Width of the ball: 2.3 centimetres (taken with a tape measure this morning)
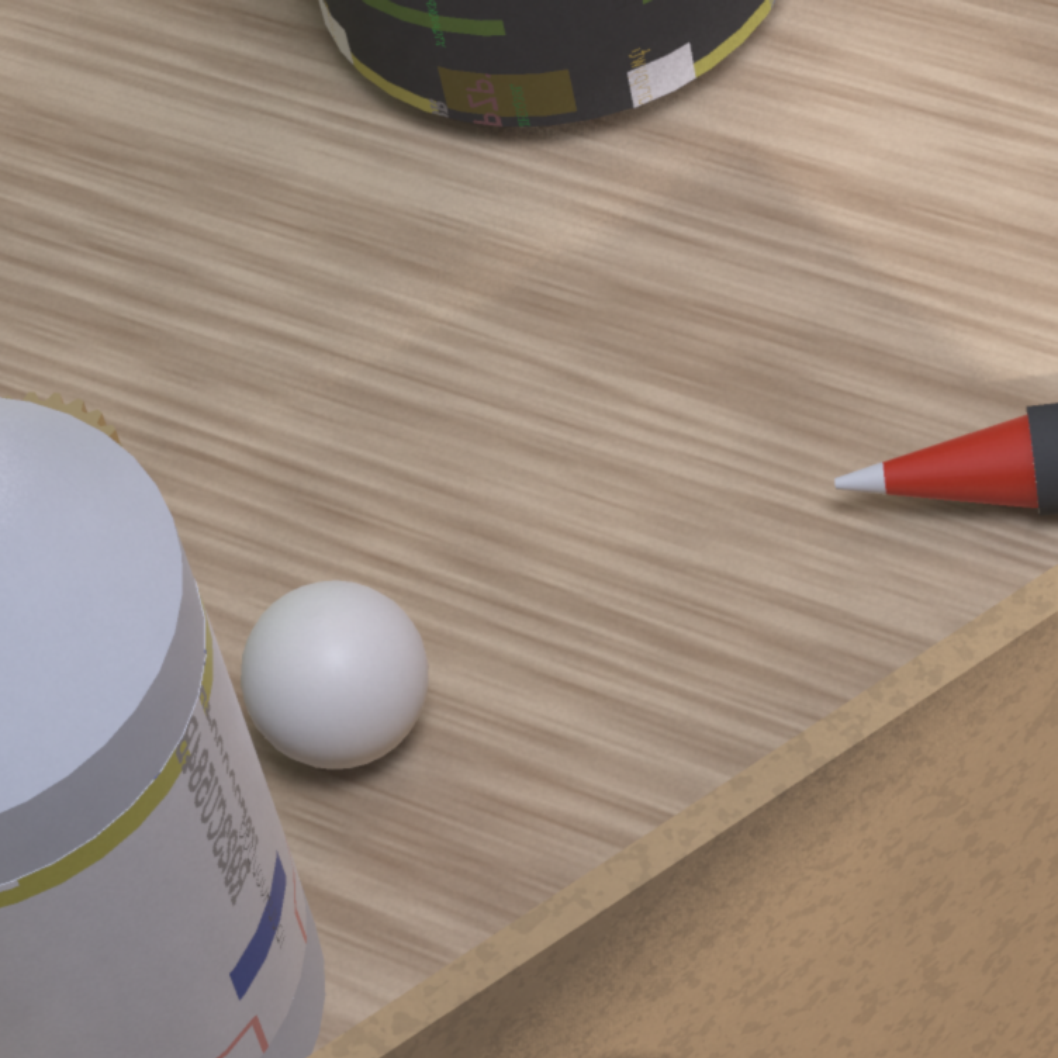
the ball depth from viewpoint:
55 centimetres.
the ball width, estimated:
2.3 centimetres.
